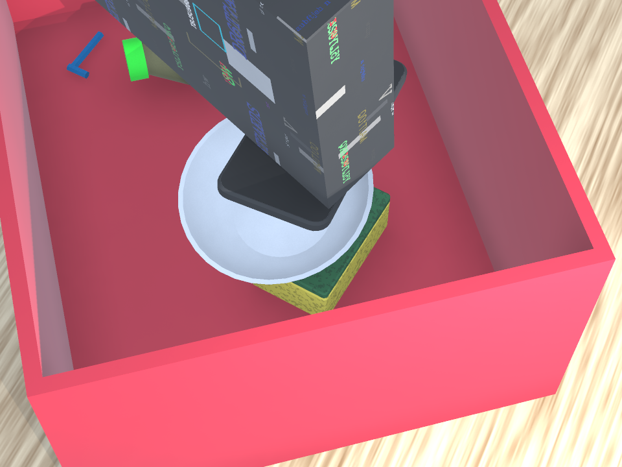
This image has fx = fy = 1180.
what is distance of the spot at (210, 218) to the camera ~753 mm
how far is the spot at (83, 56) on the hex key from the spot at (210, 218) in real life ~205 mm
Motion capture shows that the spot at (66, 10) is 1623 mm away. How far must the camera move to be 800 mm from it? 823 mm
